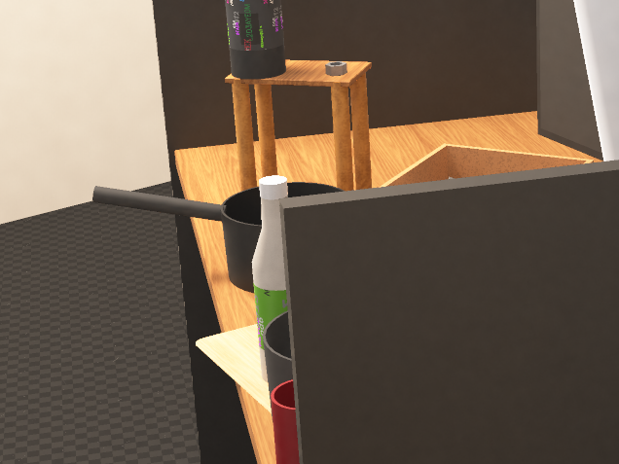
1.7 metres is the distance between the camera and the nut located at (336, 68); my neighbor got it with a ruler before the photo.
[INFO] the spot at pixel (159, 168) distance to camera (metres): 4.067
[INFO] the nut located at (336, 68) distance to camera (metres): 1.7
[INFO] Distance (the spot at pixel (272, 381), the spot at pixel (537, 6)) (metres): 0.694
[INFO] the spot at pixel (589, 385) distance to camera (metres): 0.877
